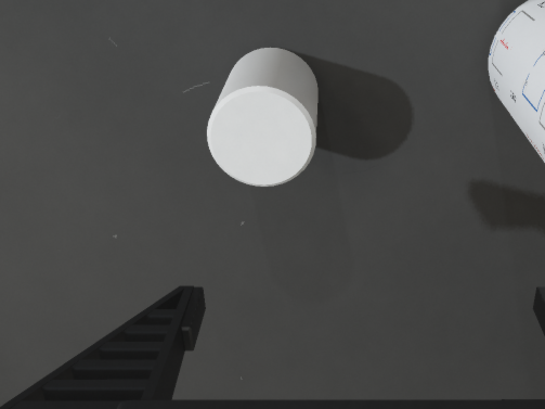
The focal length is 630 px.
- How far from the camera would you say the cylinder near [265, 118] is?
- Approx. 21.8 cm.
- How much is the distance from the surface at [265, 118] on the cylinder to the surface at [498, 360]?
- Approx. 20.1 cm.
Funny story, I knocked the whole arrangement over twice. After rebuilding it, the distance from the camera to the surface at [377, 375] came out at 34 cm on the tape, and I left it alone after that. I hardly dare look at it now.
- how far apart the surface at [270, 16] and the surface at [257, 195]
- Approx. 8.2 cm.
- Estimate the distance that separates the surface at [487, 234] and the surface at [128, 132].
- Approx. 17.1 cm.
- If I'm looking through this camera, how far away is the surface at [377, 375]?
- 34 cm.
